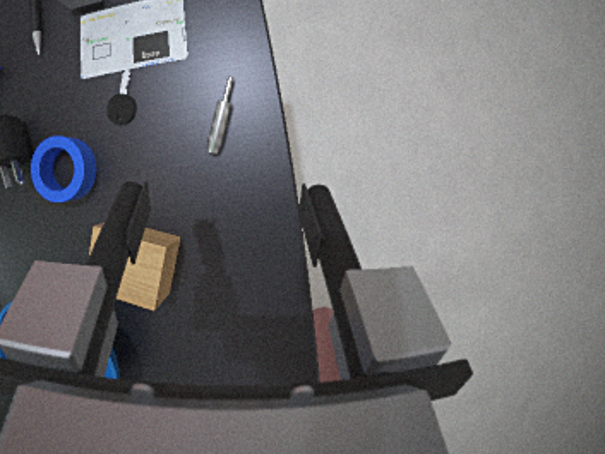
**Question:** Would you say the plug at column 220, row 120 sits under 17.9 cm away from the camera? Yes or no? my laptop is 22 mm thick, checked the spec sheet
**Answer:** no

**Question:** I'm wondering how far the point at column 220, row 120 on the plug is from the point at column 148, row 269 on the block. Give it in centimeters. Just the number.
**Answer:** 10.6

